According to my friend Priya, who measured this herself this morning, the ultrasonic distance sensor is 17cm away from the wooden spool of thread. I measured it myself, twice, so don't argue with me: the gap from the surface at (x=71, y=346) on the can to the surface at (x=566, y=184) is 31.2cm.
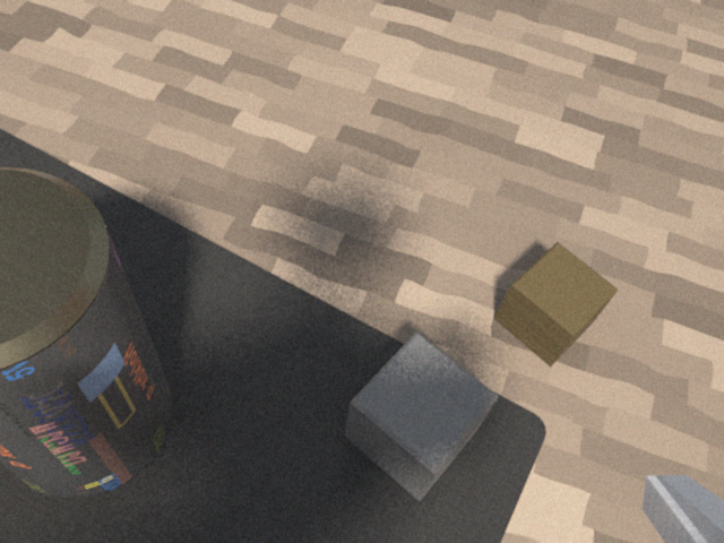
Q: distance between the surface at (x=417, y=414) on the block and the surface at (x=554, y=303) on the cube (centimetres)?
9.3cm
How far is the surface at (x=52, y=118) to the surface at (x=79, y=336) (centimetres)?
It comes to 26.2cm.
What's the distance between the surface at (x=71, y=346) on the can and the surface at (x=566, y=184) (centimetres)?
31.2cm
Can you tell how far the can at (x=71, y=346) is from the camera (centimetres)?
It's 20.7cm away.
